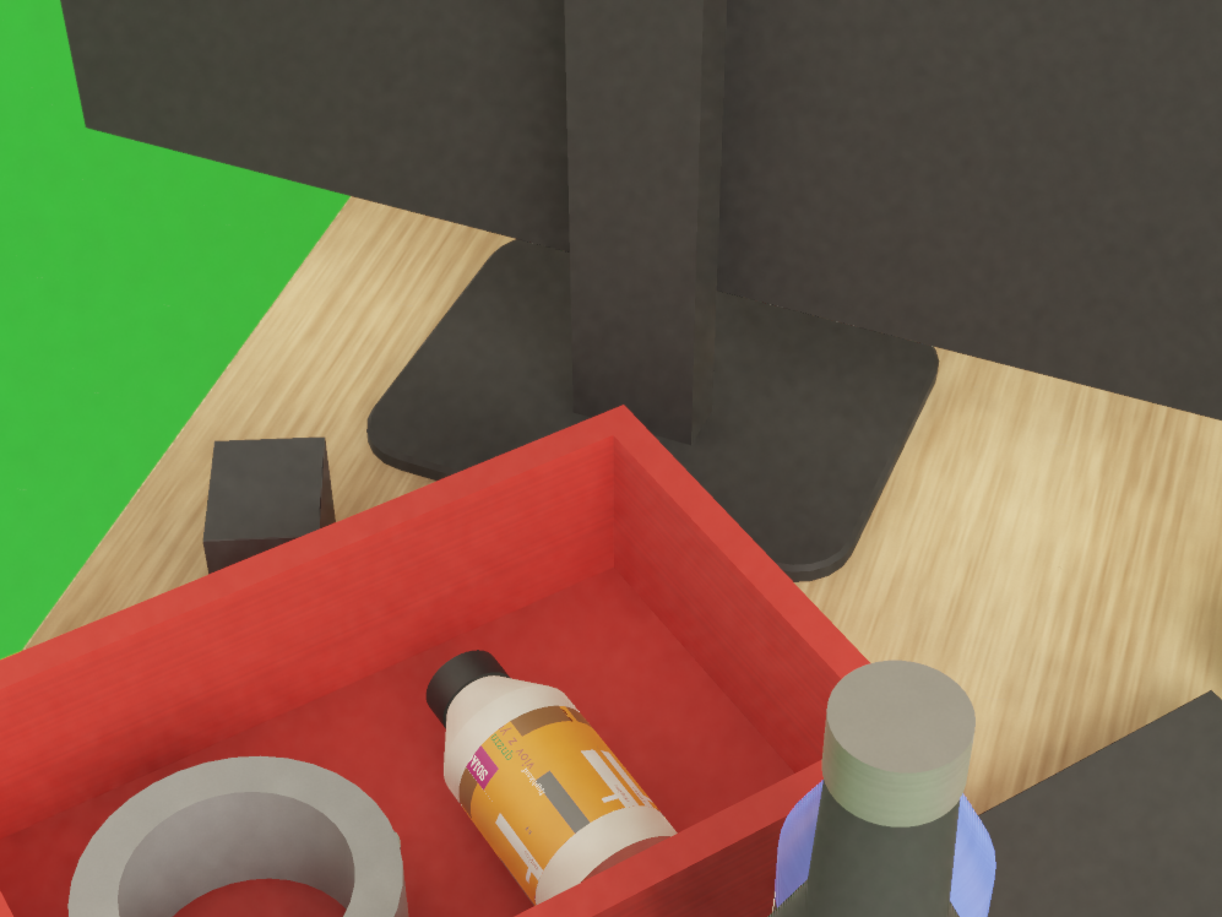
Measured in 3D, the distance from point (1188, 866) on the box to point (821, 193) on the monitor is 11.5 inches.
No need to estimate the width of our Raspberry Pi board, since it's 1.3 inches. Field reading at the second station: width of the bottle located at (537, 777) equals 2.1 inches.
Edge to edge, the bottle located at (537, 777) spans 2.1 inches.
